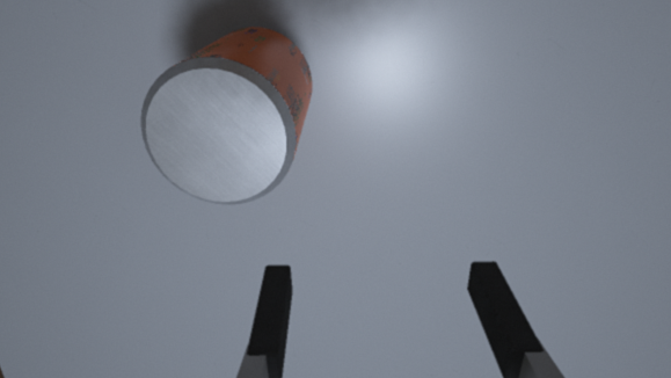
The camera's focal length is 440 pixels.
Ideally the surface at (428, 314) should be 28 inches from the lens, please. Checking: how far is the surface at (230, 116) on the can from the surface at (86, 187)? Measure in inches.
8.3
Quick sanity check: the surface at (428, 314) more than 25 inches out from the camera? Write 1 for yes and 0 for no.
0
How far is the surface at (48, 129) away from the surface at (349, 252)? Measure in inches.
9.8
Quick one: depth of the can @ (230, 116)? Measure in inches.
7.7
